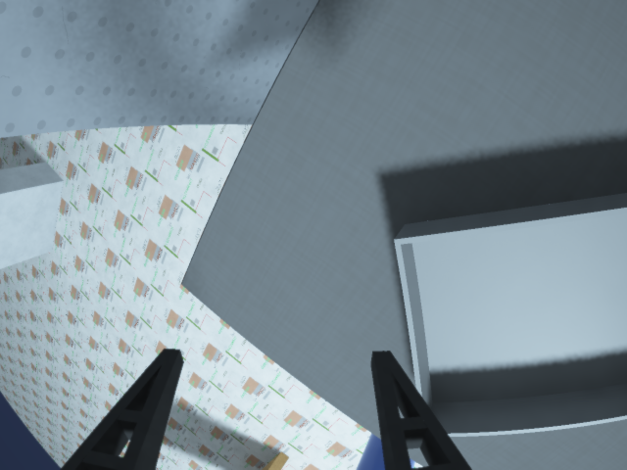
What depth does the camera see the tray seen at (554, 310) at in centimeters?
19.3 centimeters
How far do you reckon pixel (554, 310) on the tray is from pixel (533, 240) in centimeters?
4.6 centimeters
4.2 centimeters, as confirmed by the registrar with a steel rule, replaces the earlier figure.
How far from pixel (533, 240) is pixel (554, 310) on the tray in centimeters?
4.2 centimeters
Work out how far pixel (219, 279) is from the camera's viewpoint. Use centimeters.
25.7 centimeters
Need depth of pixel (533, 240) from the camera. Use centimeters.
17.3 centimeters
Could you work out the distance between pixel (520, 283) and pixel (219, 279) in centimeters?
18.8 centimeters
